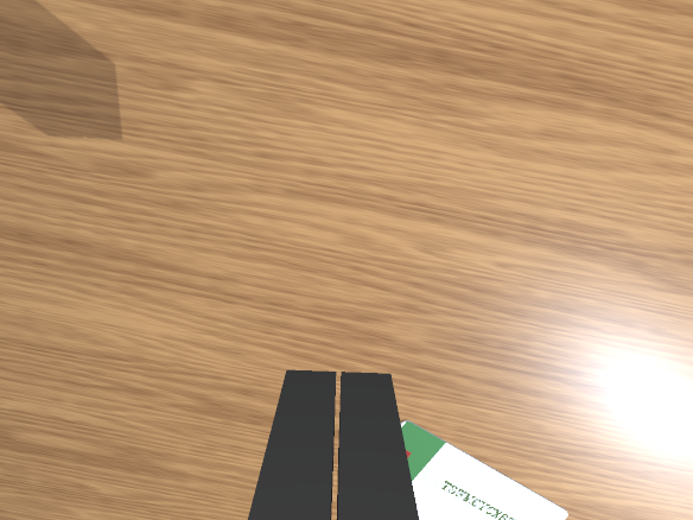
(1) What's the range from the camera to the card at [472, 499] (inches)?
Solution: Depth: 7.2 inches.
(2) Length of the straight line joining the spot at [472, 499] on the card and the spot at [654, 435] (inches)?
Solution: My estimate is 3 inches.
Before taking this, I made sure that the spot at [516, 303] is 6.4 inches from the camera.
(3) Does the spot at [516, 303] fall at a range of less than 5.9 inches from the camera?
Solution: no
